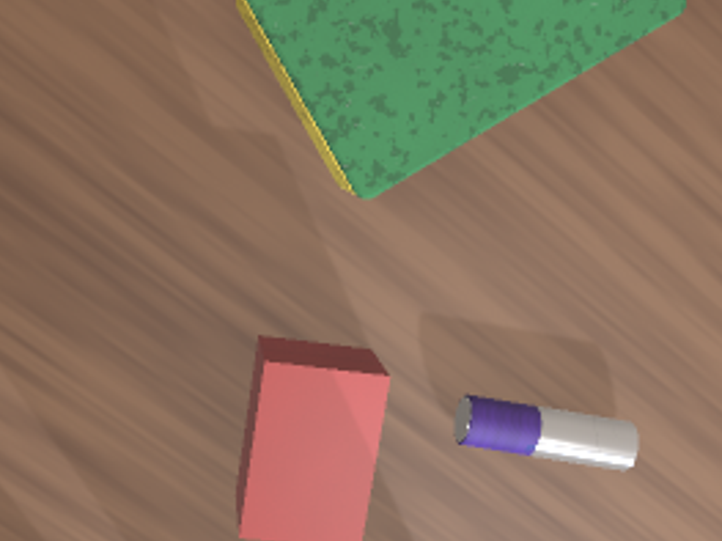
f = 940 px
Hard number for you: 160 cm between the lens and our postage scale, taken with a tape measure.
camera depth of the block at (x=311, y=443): 23.8 cm
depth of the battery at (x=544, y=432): 26.3 cm
